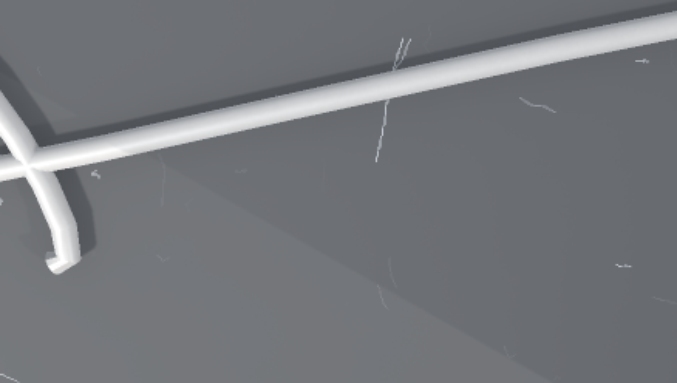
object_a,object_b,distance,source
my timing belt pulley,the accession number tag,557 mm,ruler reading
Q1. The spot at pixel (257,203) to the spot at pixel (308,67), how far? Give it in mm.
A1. The 3D distance between the spot at pixel (257,203) and the spot at pixel (308,67) comes to 31 mm.

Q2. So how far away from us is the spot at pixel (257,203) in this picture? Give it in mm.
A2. In camera coordinates, the spot at pixel (257,203) has a depth of 232 mm.

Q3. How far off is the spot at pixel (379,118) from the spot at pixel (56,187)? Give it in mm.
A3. The segment joining the spot at pixel (56,187) and the spot at pixel (379,118) has a length of 68 mm.

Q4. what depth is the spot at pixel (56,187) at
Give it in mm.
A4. The camera sees the spot at pixel (56,187) at a depth of 232 mm.

